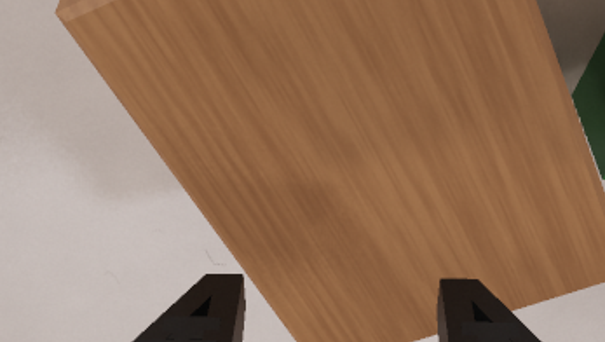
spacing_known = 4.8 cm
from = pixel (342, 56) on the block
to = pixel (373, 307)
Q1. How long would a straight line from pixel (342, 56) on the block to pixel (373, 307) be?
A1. Between pixel (342, 56) on the block and pixel (373, 307), the distance is 4.8 cm.

